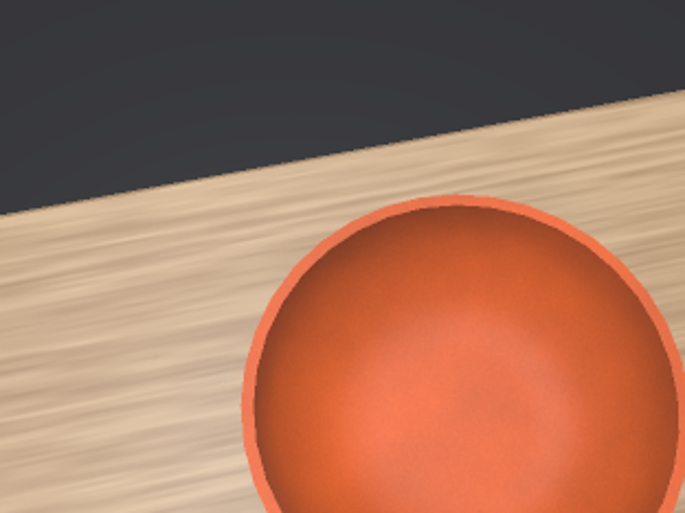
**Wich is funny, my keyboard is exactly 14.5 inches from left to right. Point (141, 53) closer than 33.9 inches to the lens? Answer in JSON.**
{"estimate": false}

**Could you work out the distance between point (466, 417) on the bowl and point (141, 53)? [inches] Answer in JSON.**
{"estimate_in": 37.2}

